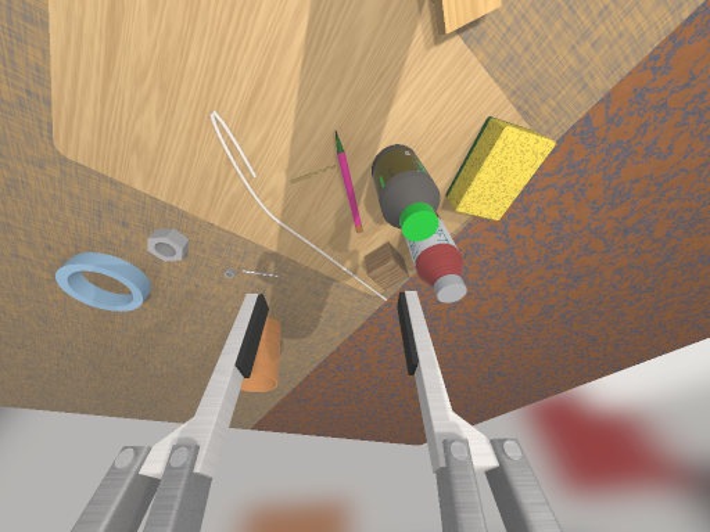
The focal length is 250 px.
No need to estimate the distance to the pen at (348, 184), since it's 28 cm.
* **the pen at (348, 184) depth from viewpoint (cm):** 28
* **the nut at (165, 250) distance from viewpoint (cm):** 32
